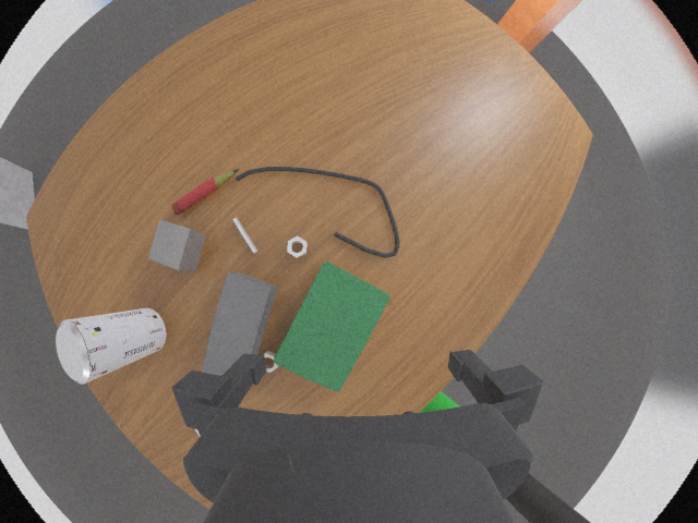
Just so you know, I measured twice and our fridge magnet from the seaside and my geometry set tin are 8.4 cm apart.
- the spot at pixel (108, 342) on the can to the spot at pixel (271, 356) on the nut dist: 16.2 cm.
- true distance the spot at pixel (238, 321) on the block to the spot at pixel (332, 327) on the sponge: 8.7 cm.
